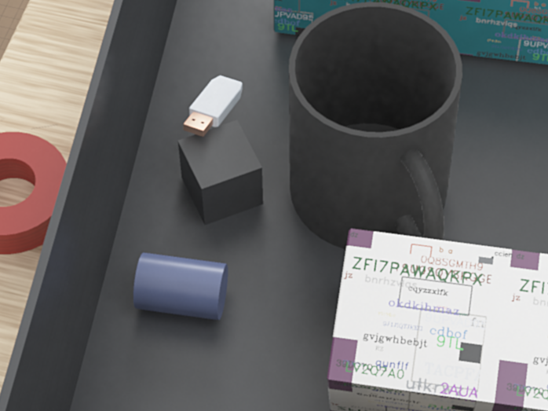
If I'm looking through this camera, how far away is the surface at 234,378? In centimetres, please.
84.7 cm

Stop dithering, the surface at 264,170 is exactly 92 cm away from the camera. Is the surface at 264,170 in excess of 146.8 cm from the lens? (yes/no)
no

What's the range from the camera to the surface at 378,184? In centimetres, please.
83.6 cm

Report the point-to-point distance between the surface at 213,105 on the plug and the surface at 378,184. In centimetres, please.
11.3 cm

